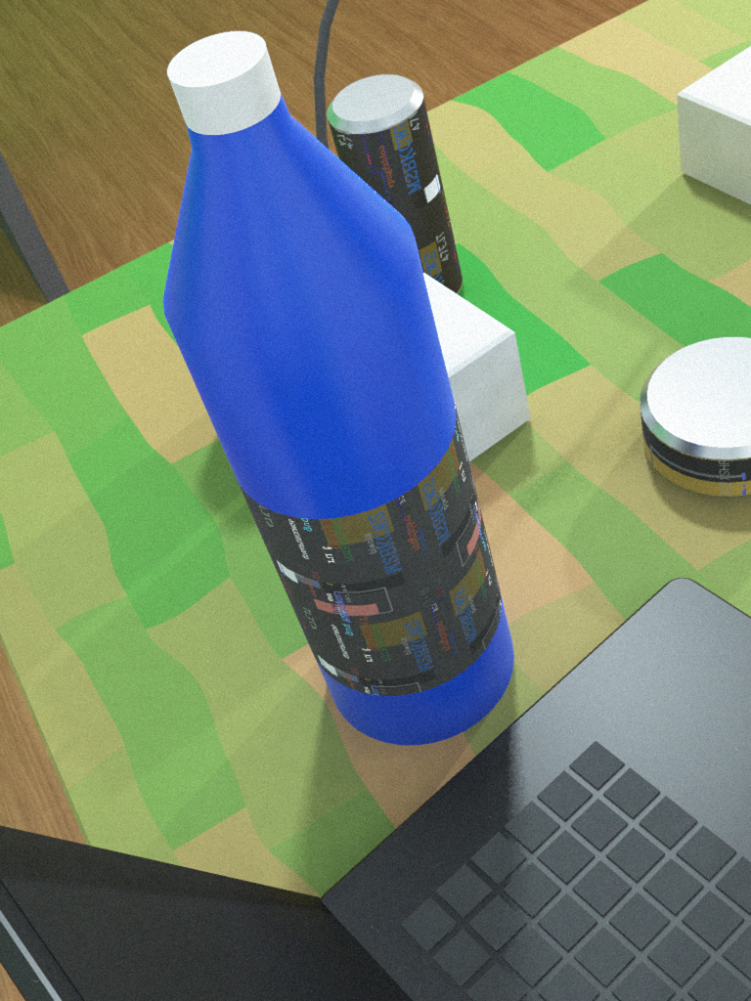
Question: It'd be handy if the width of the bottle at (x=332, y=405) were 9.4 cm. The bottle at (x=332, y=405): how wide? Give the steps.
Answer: Depth ~ 44.9 cm
Edges: (218, 435), (438, 339)
Size in pixels = sqrt((438 - 218)**2 + (435 - 339)**2) = 240 px
Focal length ~ 1280 px
Real size = depth * size in pixels / focal length = 44.9 * 240 / 1280 = 8.4 cm
